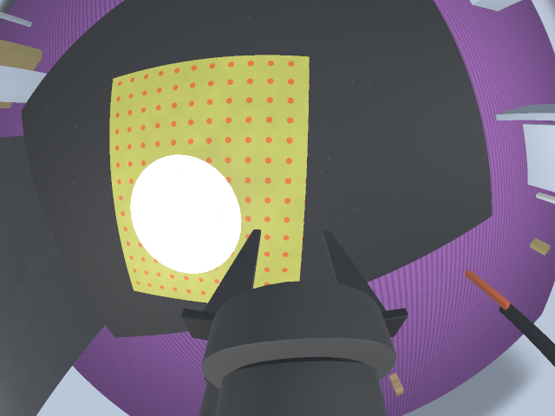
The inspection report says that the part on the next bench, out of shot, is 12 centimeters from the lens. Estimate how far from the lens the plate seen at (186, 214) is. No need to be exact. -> 29 centimeters
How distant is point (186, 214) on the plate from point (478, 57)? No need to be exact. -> 216 centimeters
